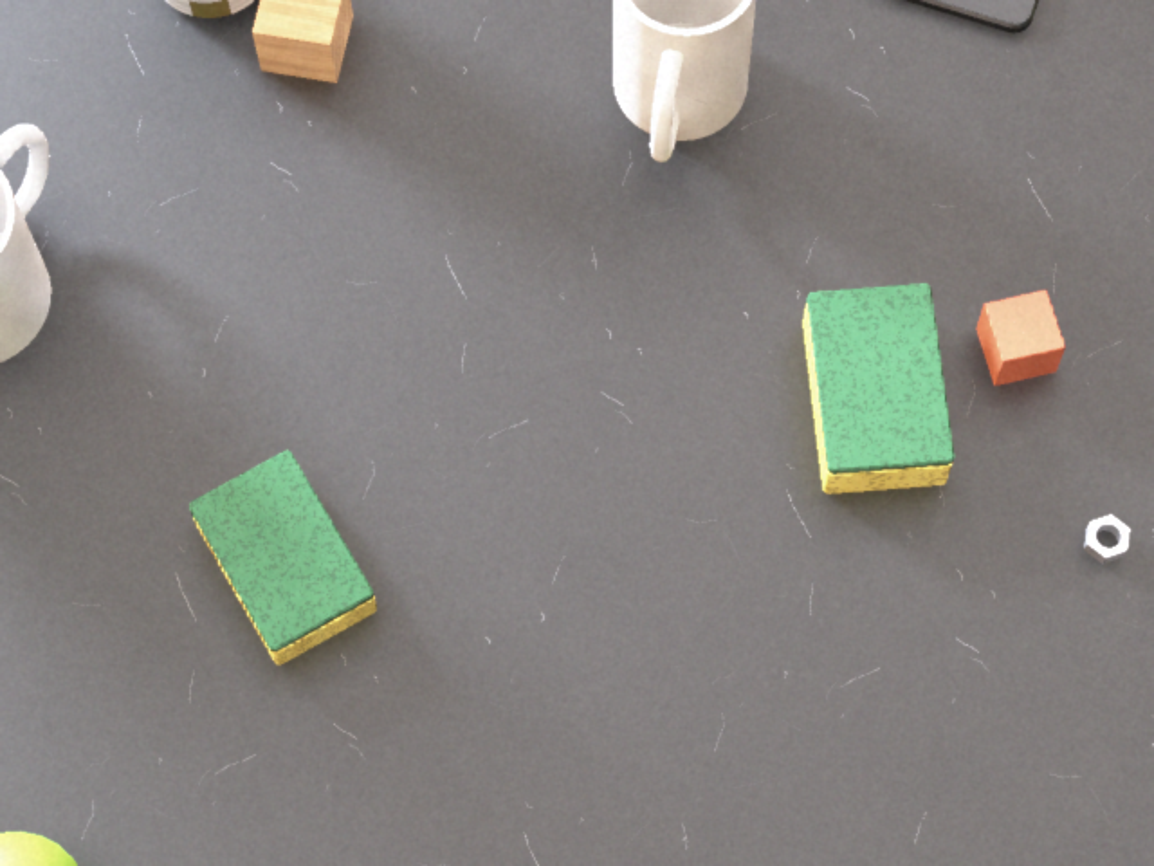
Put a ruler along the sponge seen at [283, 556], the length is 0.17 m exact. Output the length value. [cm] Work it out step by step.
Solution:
Physical size ≈ 17.0 cm (given)
Answer: 17.0 cm
